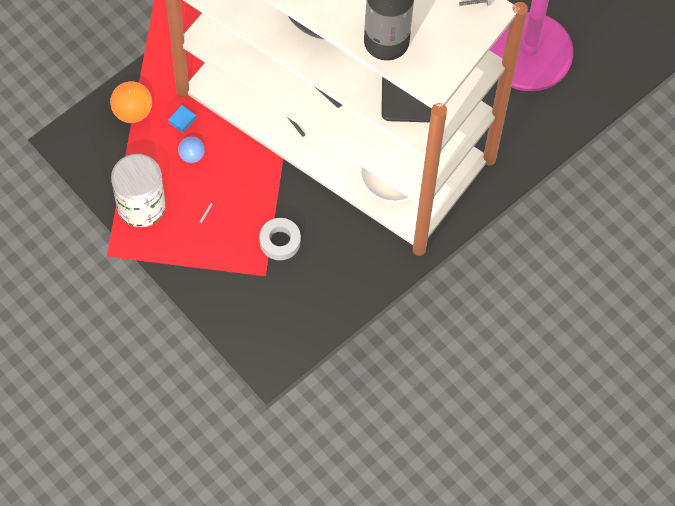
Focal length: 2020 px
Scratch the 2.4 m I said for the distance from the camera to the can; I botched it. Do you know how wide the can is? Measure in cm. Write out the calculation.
Depth: about 296.1 cm
Endpoints: (114, 194), (163, 187)
Size in pixels = sqrt((163 - 114)^2 + (194 - 187)^2) = 49 px
True size = depth * size in pixels / focal length = 296.1 * 49 / 2020 = 7.2 cm
